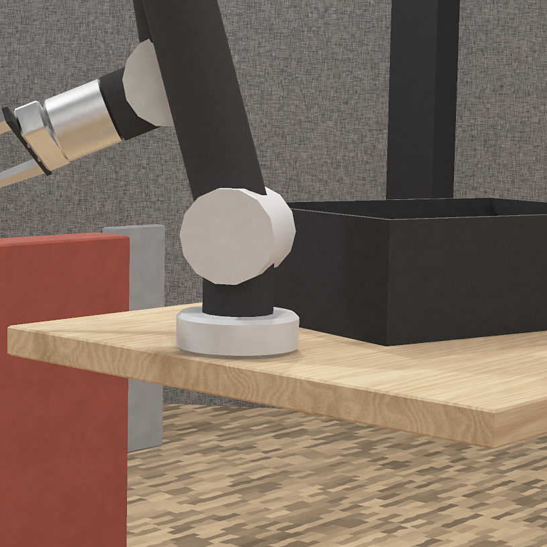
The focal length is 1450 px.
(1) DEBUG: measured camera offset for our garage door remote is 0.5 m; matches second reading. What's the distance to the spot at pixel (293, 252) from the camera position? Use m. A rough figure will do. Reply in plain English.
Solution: In camera coordinates, the spot at pixel (293, 252) has a depth of 1.5 m.
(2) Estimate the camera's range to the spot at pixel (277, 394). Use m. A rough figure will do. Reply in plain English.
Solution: The depth of the spot at pixel (277, 394) is 1.2 m.
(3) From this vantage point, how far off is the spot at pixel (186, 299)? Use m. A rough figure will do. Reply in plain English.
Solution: The camera depth at the spot at pixel (186, 299) is 4.7 m.
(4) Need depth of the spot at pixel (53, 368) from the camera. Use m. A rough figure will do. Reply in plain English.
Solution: Measured from the camera, the spot at pixel (53, 368) is 2.7 m away.
